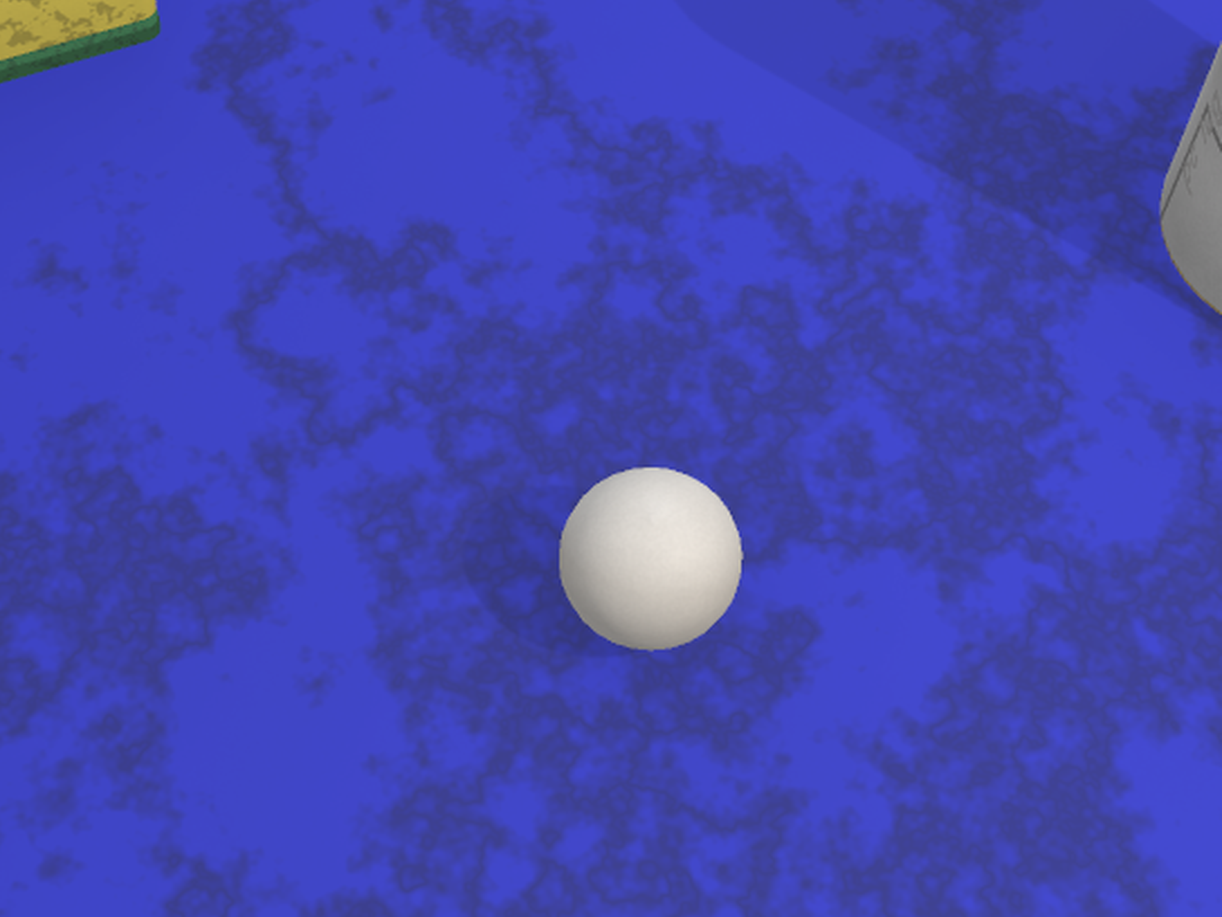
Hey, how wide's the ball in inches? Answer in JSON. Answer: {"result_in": 1.2}
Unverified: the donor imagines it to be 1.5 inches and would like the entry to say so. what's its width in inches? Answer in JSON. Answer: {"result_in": 1.2}
